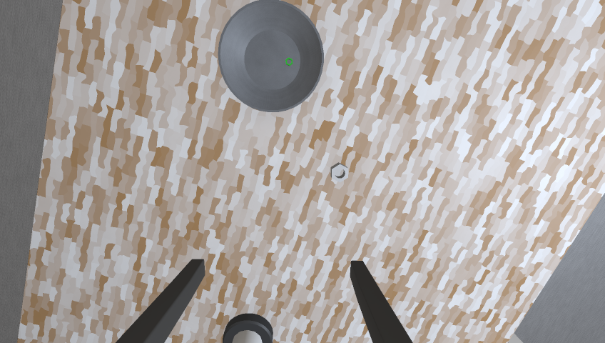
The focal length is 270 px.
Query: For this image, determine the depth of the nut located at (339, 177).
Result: 43cm
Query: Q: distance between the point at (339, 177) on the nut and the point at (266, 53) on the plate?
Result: 21.2cm
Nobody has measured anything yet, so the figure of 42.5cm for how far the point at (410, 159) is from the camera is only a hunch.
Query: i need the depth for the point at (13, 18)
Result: 89.8cm
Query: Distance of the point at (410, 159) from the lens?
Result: 43.6cm
